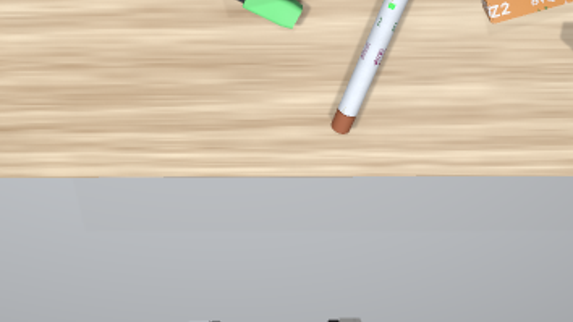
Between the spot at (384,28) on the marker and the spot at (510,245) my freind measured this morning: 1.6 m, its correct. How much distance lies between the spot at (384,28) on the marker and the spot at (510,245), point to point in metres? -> 1.6
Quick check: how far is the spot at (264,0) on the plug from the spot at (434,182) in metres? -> 1.42
